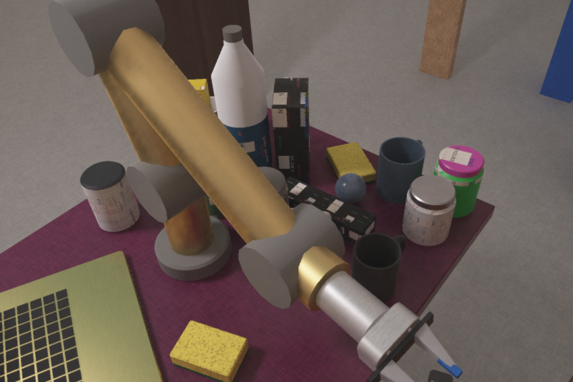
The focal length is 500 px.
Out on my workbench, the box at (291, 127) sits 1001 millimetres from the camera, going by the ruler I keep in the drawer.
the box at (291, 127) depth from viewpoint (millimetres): 1001
